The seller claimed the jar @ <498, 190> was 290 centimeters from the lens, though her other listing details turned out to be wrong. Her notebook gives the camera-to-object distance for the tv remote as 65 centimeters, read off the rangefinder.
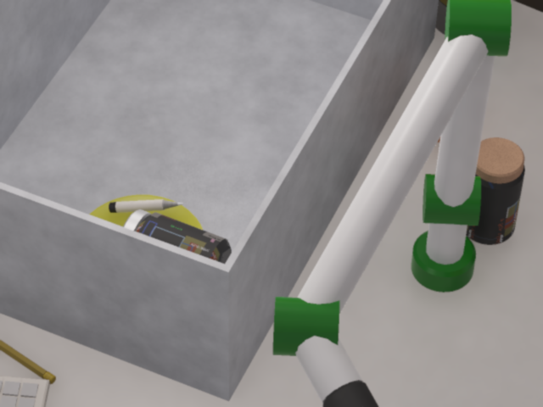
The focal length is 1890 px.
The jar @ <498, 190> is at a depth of 206 centimeters.
